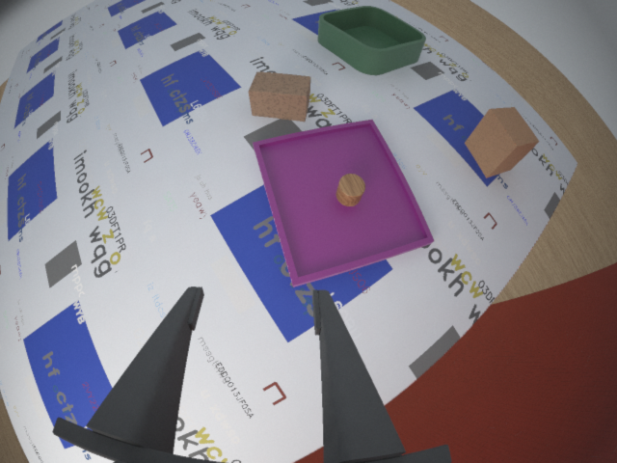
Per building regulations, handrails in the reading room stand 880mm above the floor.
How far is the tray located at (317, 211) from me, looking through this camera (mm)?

325

